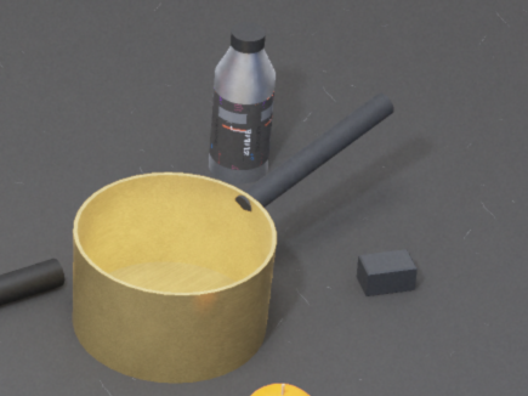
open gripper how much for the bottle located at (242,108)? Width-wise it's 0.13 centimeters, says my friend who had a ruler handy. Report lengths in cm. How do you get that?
0.13 centimeters can't be right, so I'll go by the picture.
Depth ≈ 373.4 cm
Edge pixels: (212, 100), (272, 105)
Size in the image = sqrt((272 - 212)^2 + (105 - 100)^2) = 60 px
Focal length ≈ 4260 px
True size = depth * size in the image / focal length = 373.4 * 60 / 4260 = 5.3 cm
